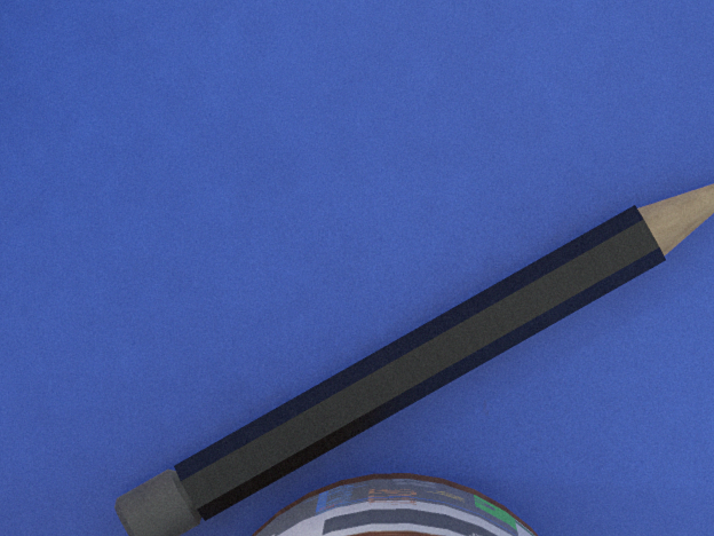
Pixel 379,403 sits 95.8 centimetres from the camera.
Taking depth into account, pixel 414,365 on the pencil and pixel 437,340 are 0.5 centimetres apart.
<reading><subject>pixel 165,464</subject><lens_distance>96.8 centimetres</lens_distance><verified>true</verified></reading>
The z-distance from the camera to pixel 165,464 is 96.8 centimetres.
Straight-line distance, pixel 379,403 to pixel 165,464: 3.7 centimetres.
